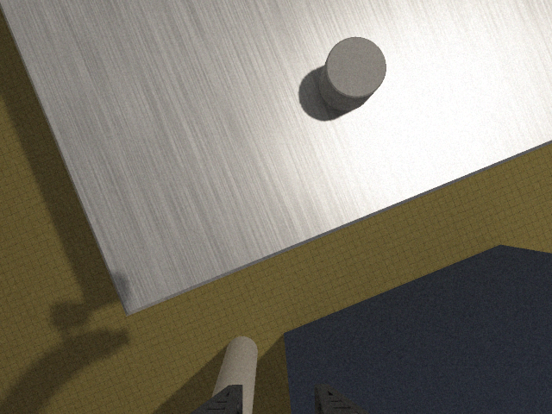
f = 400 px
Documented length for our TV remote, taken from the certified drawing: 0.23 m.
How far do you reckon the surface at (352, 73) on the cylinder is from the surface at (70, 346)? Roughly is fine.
1.23 m
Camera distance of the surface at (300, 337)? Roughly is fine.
1.06 m
